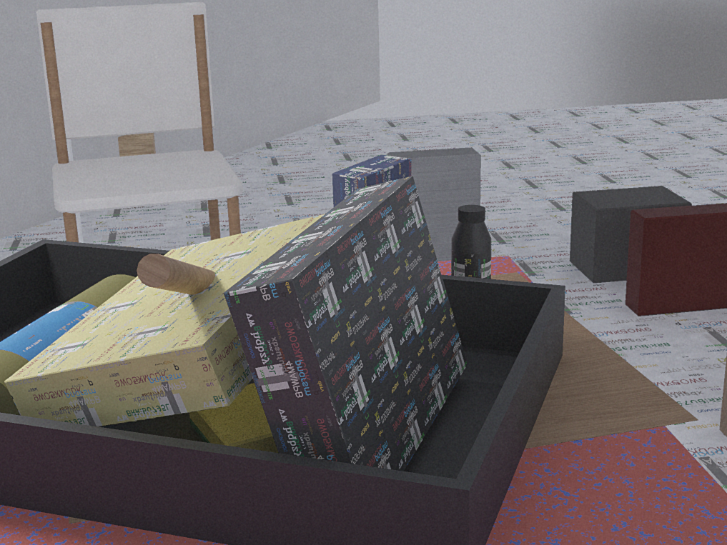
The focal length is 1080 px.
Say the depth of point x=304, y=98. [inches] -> Approx. 211.1 inches.
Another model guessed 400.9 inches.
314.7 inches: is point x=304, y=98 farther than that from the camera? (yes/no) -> No.
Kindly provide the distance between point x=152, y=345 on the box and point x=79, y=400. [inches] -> Approx. 3 inches.
